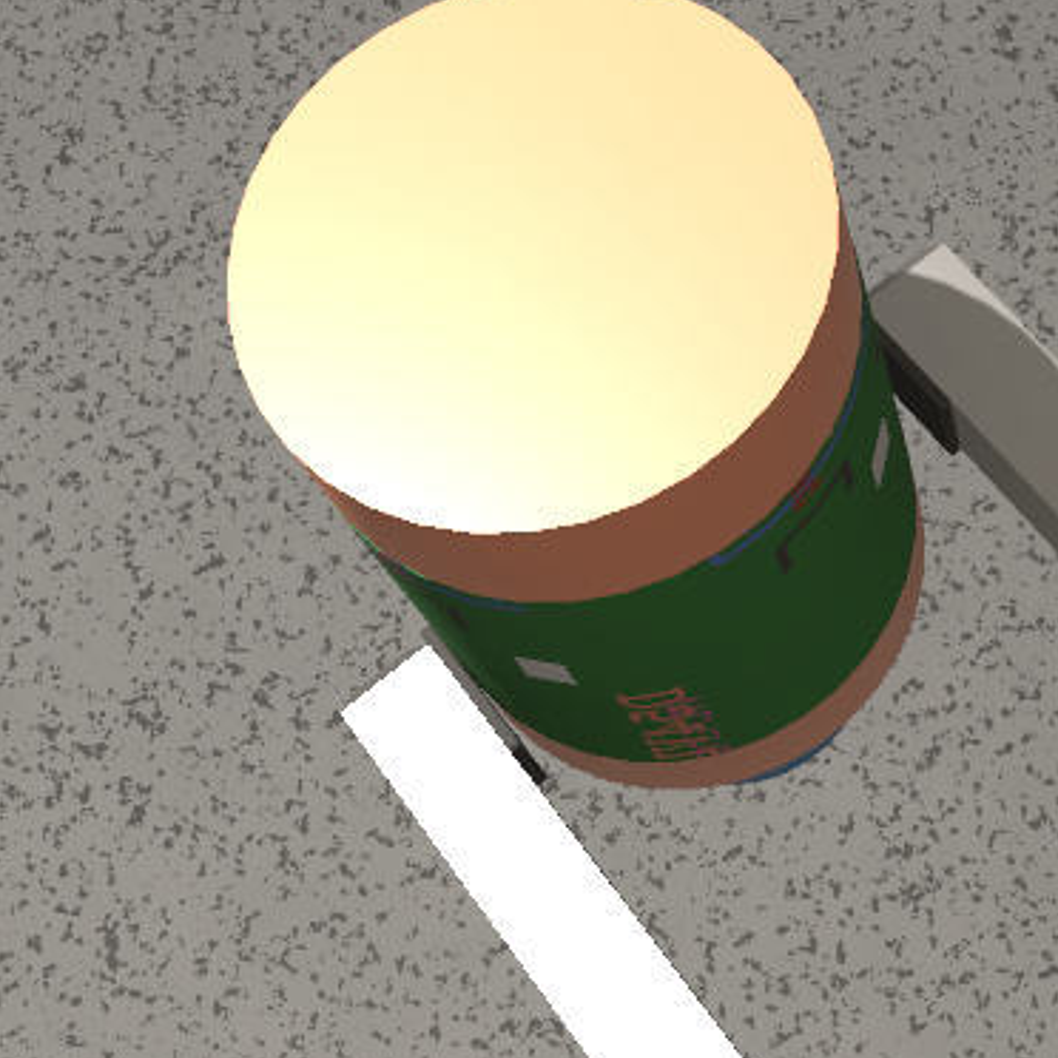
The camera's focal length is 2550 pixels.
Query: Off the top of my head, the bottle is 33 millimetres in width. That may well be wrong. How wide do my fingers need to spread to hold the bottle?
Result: Roughly 46 millimetres.
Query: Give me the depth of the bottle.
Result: Roughly 189 millimetres.
